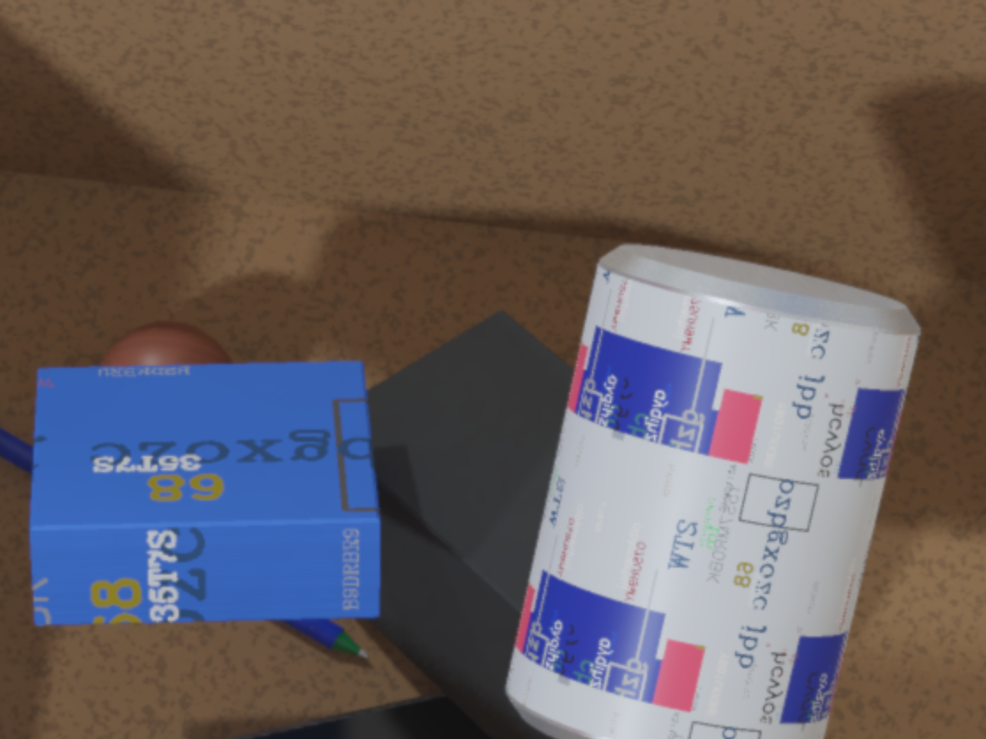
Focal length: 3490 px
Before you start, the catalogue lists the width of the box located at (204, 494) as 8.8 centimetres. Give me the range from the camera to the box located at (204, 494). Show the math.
Physical size ~ 8.8 cm (your figure)
Edges: (33, 497), (375, 489)
Apparent size = sqrt((375 - 33)**2 + (497 - 489)**2) = 342 px
Distance = focal length * physical size / apparent size = 3490 * 8.8 / 342 = 89.8 cm
